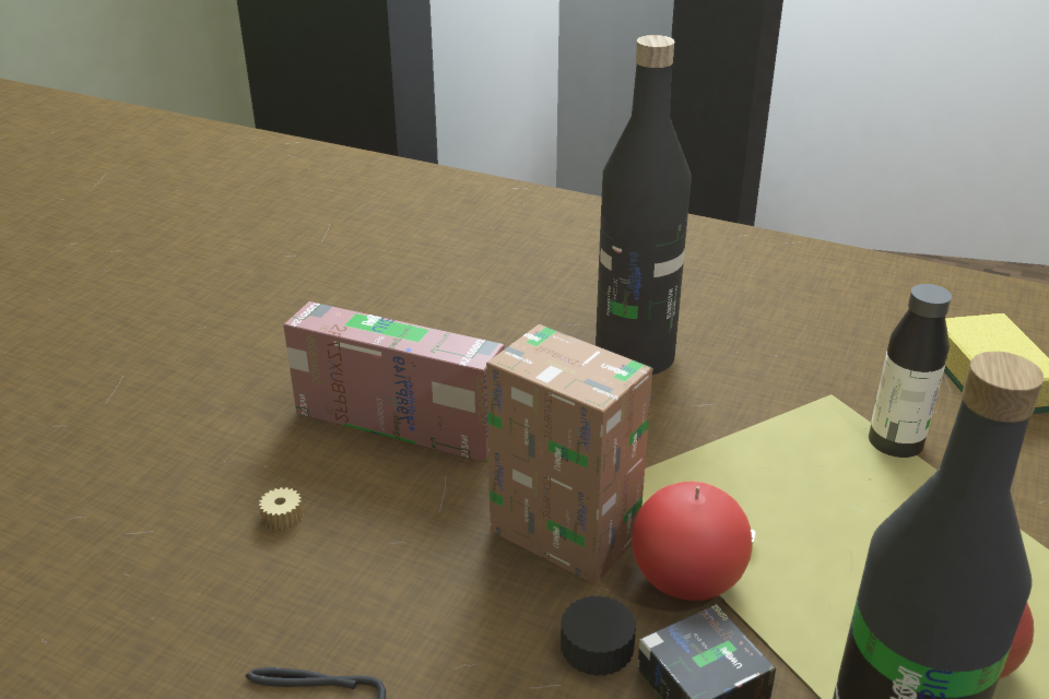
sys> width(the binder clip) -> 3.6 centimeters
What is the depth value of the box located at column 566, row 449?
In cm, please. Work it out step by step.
Actual size ≈ 11.2 cm
Endpoints: (488, 448), (645, 460)
Size in pixels = sqrt((645 - 488)^2 + (460 - 448)^2) = 157 px
Focal length ≈ 1070 px
Depth = focal length * actual size / size in pixels = 1070 * 11.2 / 157 = 76.3 cm
